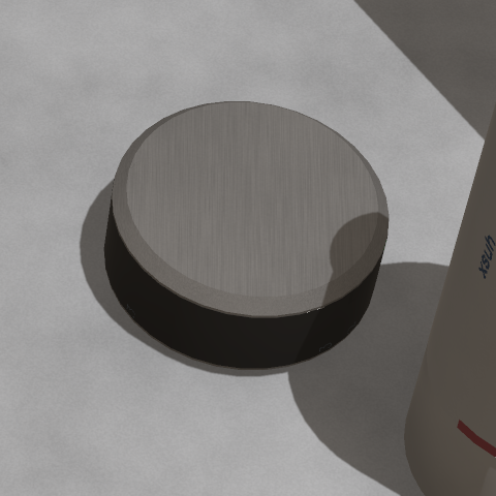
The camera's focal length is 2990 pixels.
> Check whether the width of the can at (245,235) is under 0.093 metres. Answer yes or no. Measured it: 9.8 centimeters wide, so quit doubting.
no
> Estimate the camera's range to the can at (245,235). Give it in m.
1.06 metres
